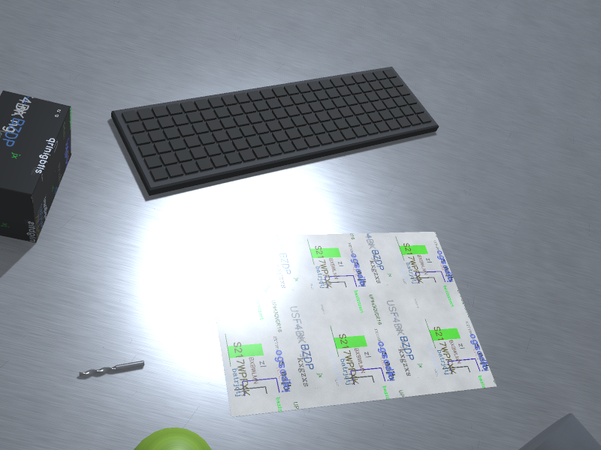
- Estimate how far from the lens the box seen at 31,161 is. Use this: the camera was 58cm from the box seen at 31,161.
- 58cm
